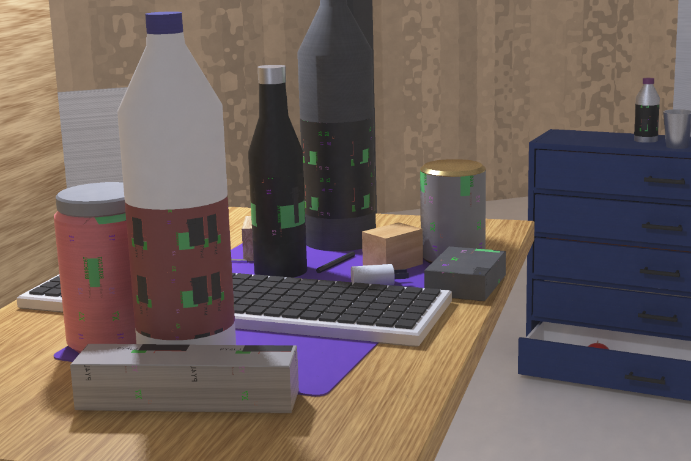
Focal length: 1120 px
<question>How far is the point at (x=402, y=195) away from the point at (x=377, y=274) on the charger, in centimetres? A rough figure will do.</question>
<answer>368 cm</answer>
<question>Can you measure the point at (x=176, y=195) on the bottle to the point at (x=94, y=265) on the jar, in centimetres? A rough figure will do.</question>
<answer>13 cm</answer>
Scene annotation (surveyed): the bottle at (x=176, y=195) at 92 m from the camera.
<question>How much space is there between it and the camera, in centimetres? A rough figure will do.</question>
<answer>Roughly 92 cm. The 92 m figure must have the wrong number or unit.</answer>
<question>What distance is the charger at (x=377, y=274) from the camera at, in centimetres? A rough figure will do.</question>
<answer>119 cm</answer>
